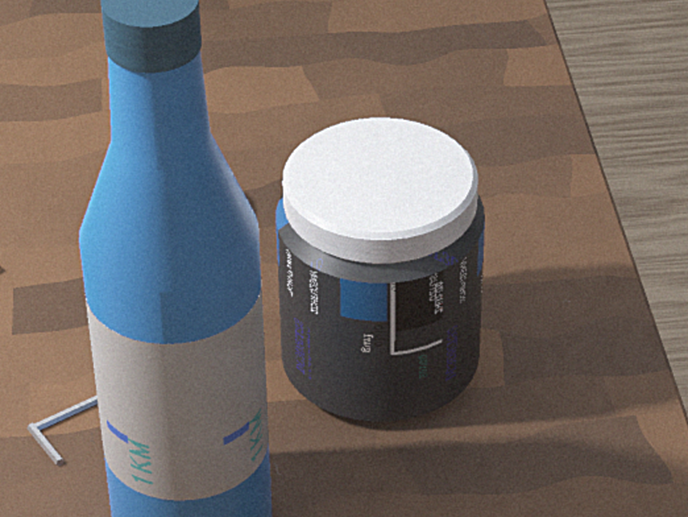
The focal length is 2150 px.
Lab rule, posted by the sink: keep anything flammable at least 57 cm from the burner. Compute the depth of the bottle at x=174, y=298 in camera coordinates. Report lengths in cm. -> ~70 cm
